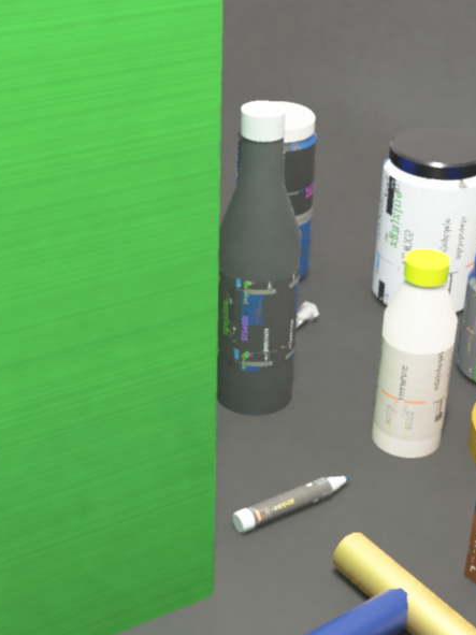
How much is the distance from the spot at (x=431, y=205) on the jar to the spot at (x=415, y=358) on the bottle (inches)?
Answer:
7.8 inches.
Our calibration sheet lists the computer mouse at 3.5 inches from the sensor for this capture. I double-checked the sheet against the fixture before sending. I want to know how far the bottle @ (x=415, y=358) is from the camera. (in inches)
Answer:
31.2 inches.
